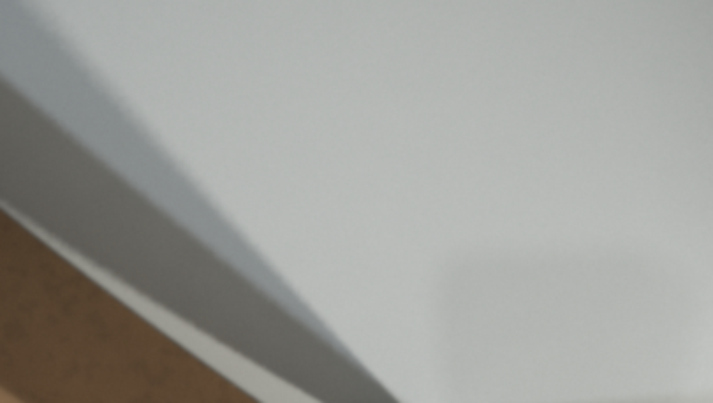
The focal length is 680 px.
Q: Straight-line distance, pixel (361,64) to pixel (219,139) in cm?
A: 2.3
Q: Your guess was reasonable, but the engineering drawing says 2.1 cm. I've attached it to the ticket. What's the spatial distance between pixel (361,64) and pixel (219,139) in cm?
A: 2.1
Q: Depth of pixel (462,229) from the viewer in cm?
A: 8.9
